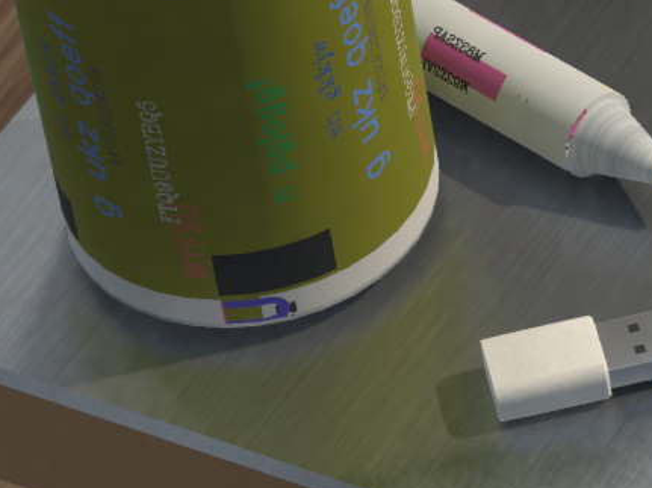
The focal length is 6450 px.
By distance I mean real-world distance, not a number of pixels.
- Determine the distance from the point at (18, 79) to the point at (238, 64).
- approx. 143.2 centimeters
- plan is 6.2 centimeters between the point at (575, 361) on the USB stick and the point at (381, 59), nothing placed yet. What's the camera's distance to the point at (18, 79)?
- approx. 249.1 centimeters
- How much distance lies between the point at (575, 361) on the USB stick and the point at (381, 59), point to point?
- approx. 6 centimeters
